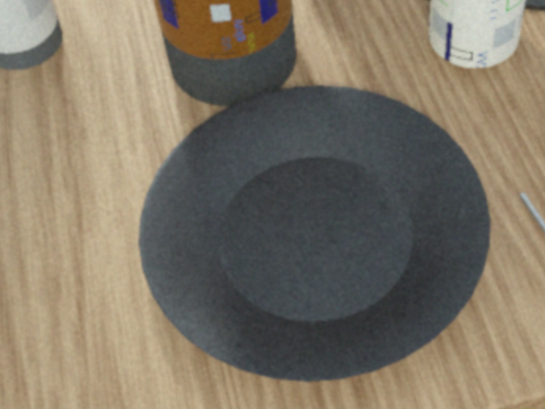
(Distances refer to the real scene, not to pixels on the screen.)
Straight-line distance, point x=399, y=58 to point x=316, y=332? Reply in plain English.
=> Measured in 3D, the distance from point x=399, y=58 to point x=316, y=332 is 18.9 centimeters.
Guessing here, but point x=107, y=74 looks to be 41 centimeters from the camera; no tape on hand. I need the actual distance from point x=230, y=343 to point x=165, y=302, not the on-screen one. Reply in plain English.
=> A straight line from point x=230, y=343 to point x=165, y=302 would be 3.8 centimeters long.
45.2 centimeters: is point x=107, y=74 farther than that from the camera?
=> Yes
